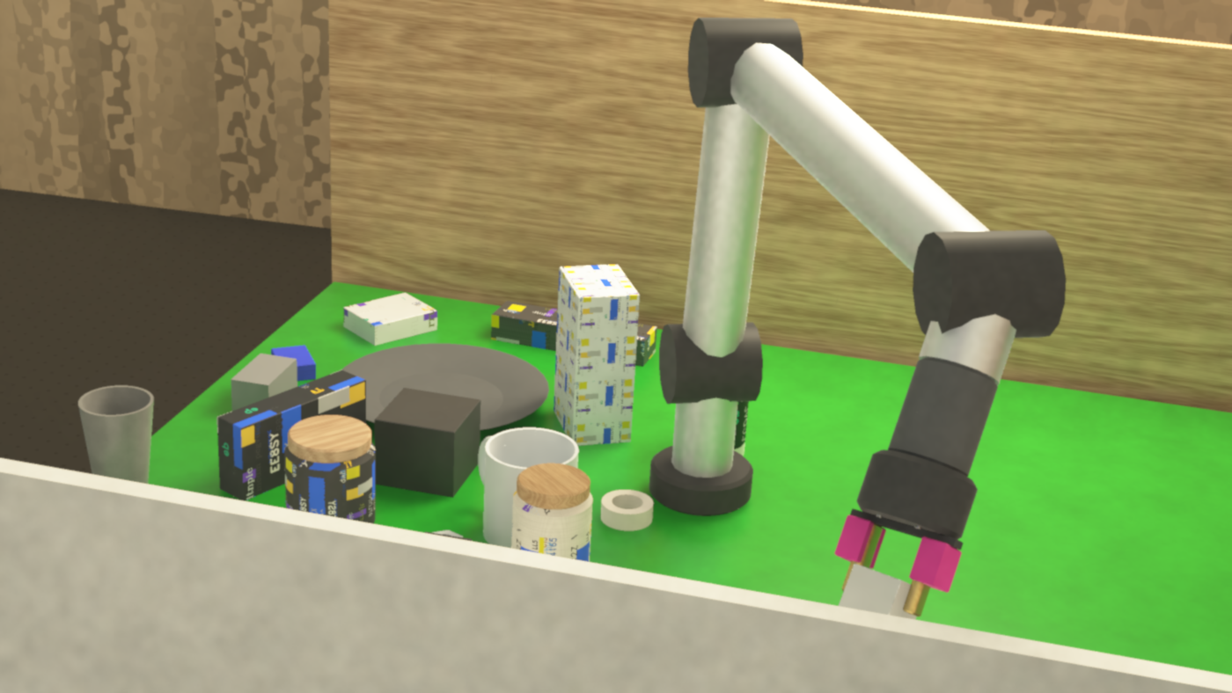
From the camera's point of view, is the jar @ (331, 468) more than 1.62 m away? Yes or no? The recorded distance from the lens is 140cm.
no
